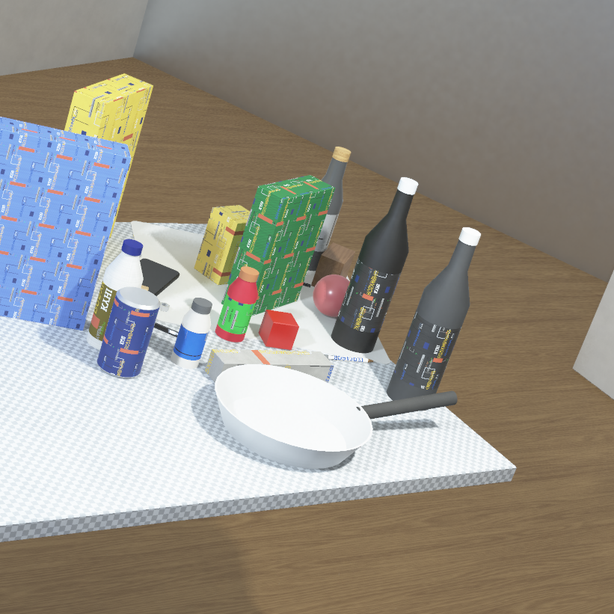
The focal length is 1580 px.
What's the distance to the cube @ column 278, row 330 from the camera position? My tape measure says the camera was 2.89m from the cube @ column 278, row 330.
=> Along the camera's viewing axis, the cube @ column 278, row 330 is 2.89m out.
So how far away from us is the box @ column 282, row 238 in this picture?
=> The distance from the camera to the box @ column 282, row 238 is 2.96m.
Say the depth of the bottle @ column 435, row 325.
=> Along the camera's viewing axis, the bottle @ column 435, row 325 is 2.79m out.
